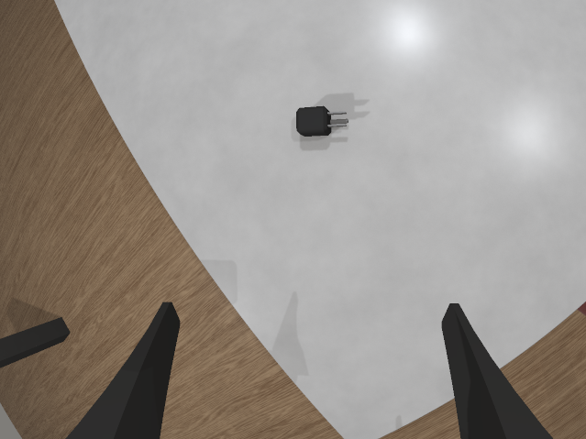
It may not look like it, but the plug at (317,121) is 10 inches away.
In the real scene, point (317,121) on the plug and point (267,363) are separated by 41 inches, point to point.
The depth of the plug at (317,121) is 10 inches.
